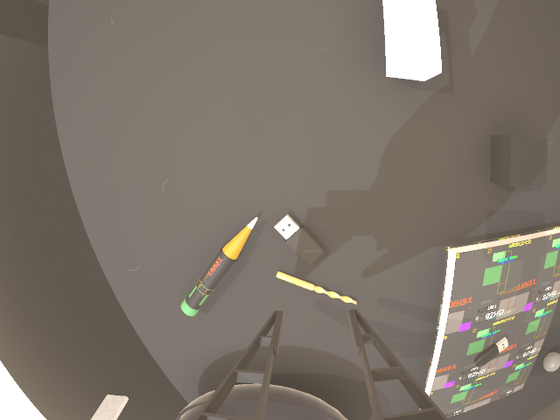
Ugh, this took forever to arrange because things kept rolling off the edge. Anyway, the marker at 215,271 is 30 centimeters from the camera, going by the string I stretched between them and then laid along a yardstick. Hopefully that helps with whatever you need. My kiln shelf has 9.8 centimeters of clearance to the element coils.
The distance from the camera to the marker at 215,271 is 30 centimeters.
